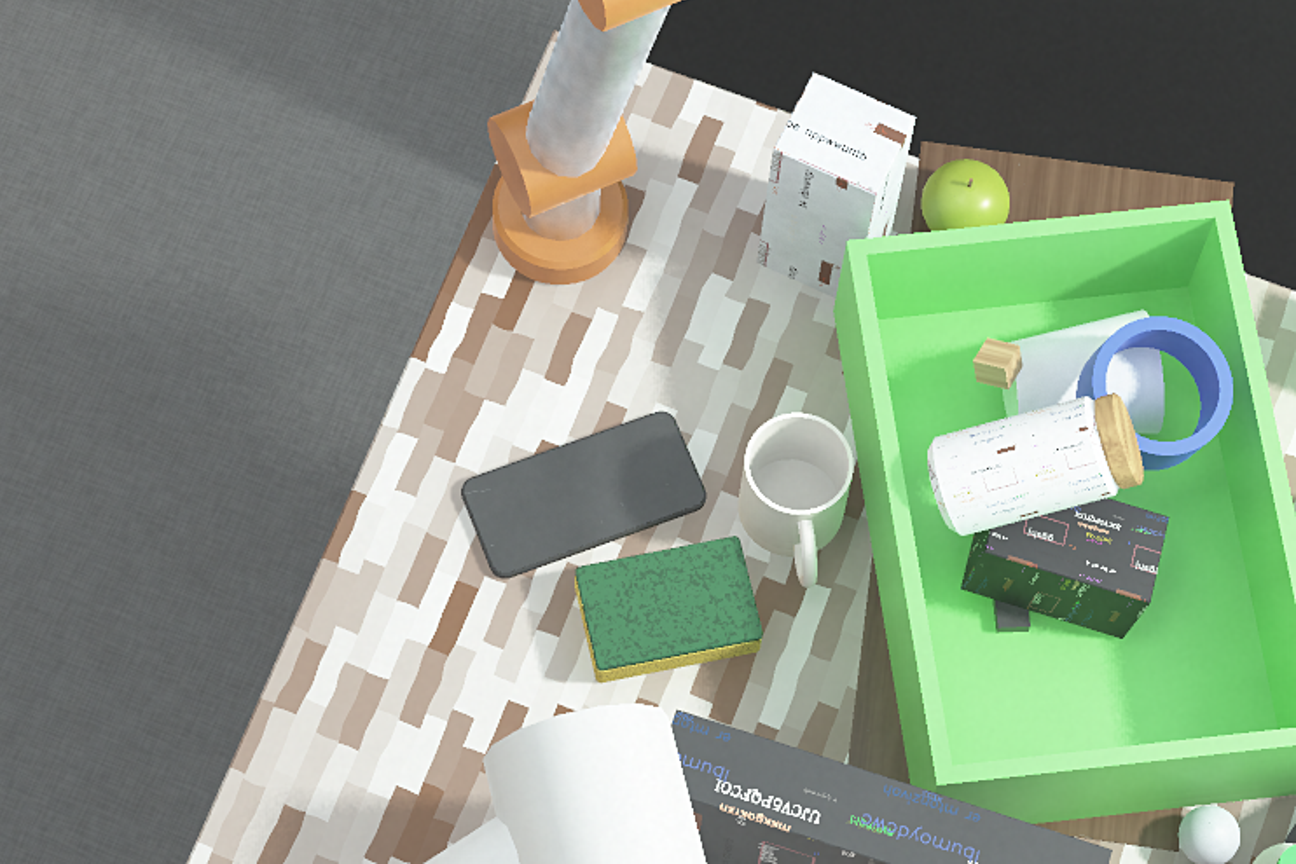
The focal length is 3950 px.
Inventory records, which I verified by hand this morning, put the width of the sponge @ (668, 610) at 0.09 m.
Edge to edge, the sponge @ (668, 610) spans 0.09 m.
